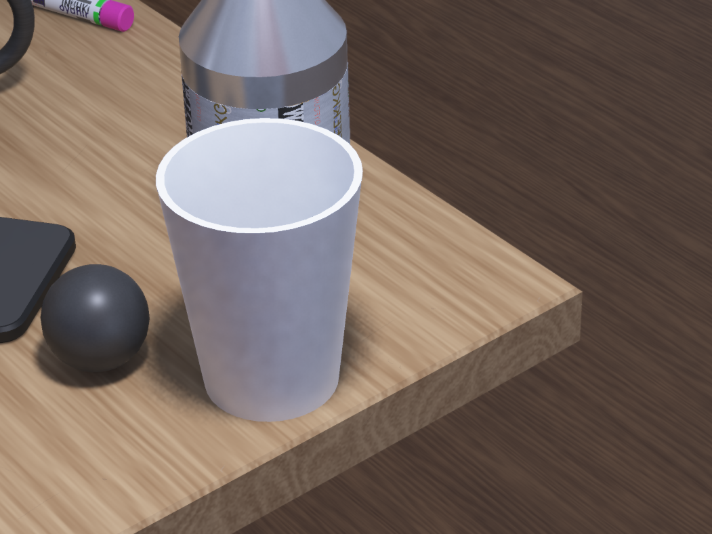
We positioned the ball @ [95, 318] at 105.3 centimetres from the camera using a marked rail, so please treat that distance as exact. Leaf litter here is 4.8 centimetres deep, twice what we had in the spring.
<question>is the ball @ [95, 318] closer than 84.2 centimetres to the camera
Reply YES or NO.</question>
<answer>NO</answer>
